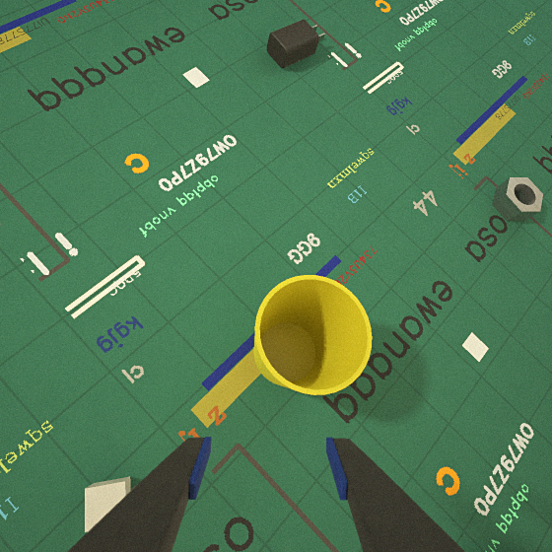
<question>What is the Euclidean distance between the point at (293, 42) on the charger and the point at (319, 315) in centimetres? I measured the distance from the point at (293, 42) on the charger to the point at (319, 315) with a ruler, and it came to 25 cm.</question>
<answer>According to the information above, 25 cm.</answer>
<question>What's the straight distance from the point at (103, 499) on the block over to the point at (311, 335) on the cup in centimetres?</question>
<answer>It comes to 16 cm.</answer>
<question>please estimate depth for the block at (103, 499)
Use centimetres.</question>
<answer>That's 22 cm.</answer>
